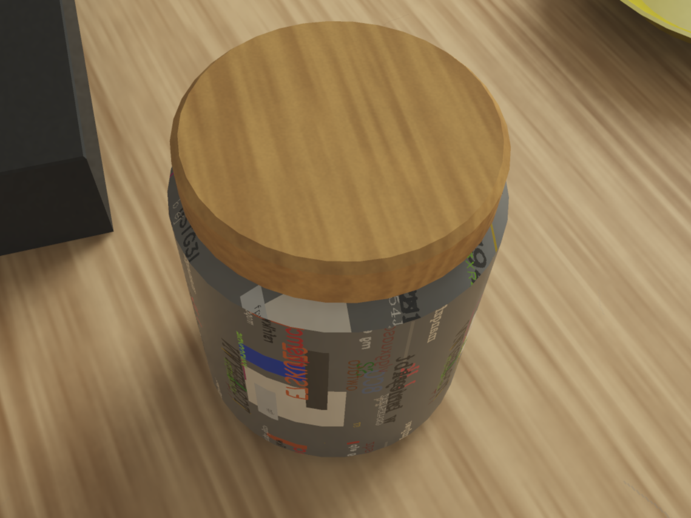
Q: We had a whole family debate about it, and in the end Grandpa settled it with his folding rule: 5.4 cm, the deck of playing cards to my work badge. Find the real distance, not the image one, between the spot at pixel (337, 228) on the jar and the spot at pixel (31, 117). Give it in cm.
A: About 15.2 cm.
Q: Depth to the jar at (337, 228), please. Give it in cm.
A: About 15.7 cm.
